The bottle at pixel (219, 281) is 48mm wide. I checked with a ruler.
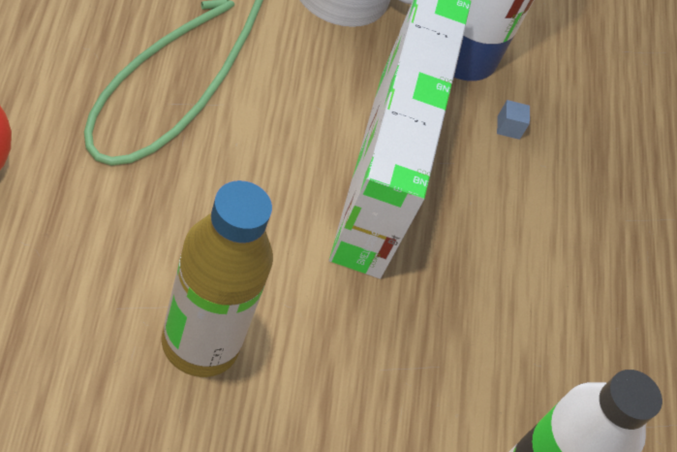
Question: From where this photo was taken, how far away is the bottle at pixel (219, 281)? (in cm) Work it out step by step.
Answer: Actual span ≈ 4.8 cm (your figure)
Endpoints: (178, 264), (262, 292)
Apparent span = √((262 - 178)² + (292 - 264)²) = 89 px
Focal length ≈ 1090 px
Distance = focal length · actual span / apparent span = 1090 · 4.8 / 89 = 58.8 cm
